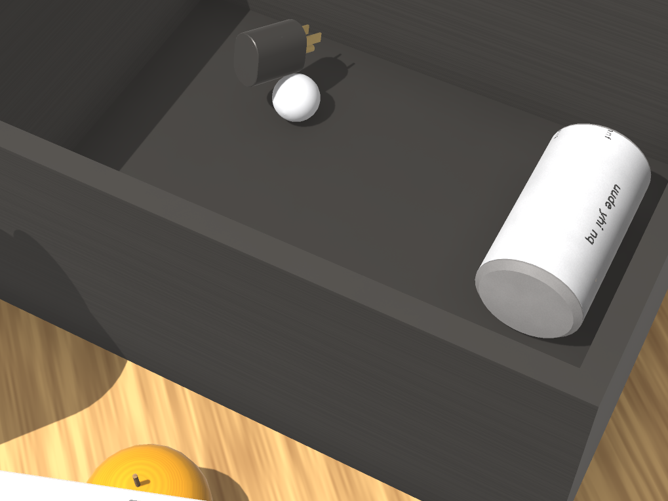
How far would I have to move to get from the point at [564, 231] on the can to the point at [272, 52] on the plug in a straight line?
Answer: Somewhere around 226mm.
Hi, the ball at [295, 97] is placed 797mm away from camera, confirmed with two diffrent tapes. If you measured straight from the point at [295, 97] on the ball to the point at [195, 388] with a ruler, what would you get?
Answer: 211mm
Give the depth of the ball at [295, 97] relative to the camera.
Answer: From what you told me, 797mm.
